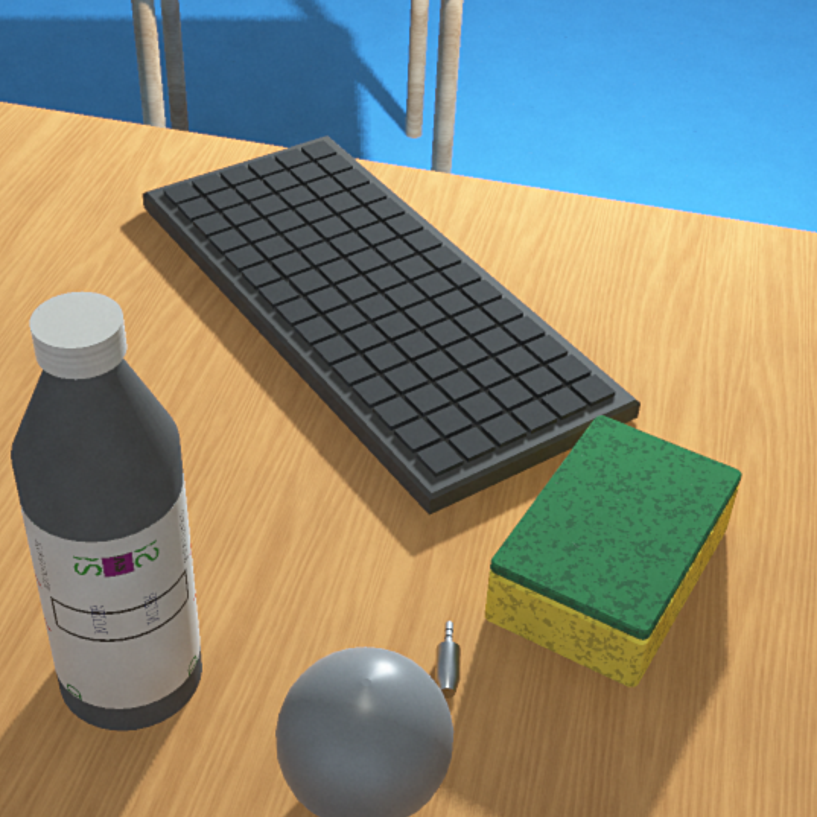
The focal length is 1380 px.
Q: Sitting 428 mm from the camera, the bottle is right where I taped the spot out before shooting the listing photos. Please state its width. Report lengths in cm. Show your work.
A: Distance ≈ 42.8 cm (from the question)
Edge pixels: (24, 526), (185, 494)
Size in pixels = √((185 - 24)² + (526 - 494)²) = 164 px
Actual size = distance · size in pixels / focal length = 42.8 · 164 / 1380 = 5.1 cm
